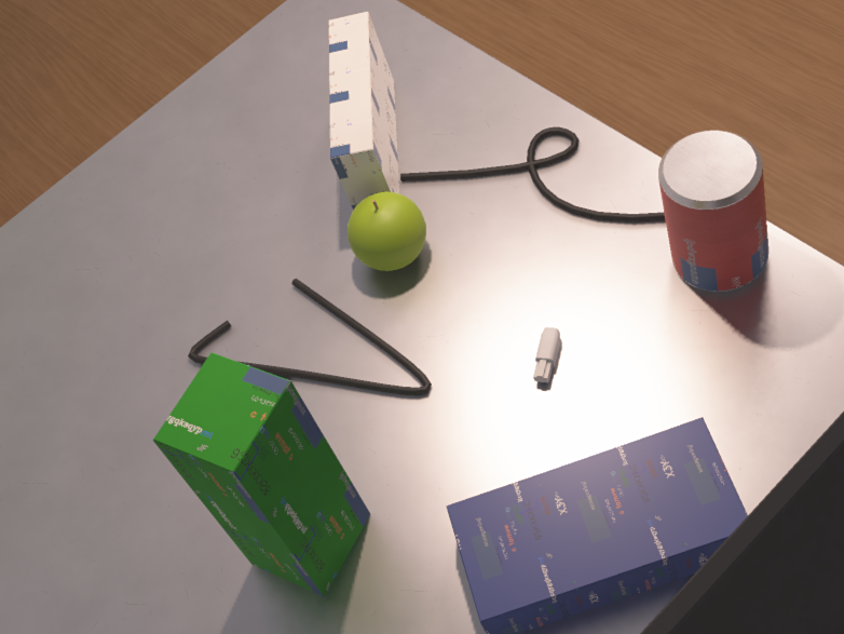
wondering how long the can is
That's around 4.9 inches.
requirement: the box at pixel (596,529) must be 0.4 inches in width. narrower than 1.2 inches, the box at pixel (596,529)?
No.
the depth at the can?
Around 38.2 inches.
